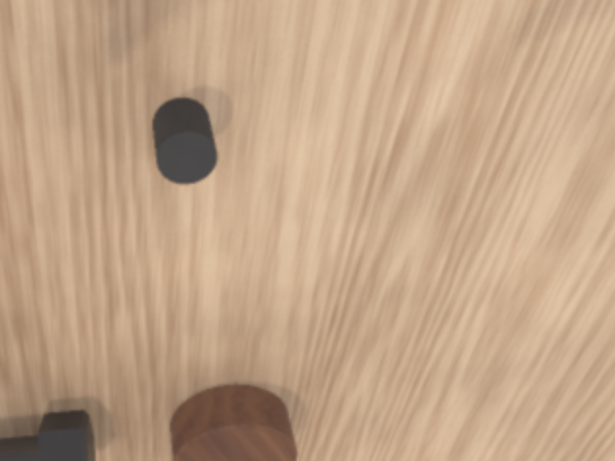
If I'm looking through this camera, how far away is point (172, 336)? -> 0.26m
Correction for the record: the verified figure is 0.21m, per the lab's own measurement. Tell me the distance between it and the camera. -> 0.21m
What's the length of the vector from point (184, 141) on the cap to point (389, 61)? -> 0.05m
